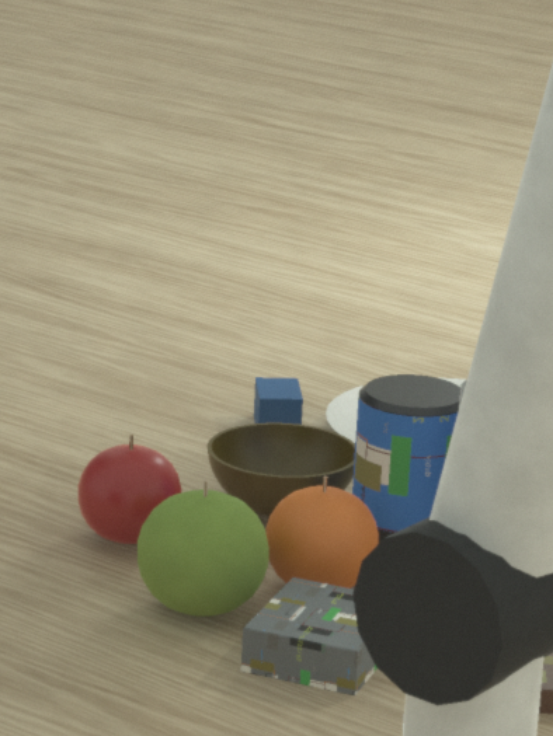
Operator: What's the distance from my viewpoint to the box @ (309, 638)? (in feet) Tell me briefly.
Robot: Depth: 4.8 ft.
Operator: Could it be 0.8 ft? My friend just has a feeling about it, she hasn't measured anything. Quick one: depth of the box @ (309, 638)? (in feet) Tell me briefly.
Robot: The box @ (309, 638) sits about 4.8 ft away.
